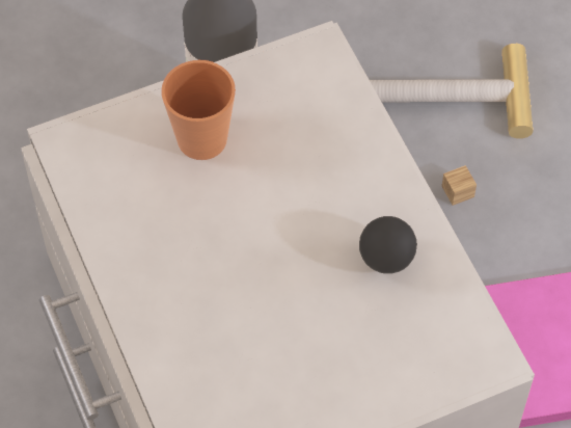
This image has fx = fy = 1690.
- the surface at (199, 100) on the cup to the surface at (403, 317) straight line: 0.28 metres
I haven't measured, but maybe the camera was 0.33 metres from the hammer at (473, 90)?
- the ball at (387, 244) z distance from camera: 1.49 metres
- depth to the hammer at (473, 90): 1.87 metres
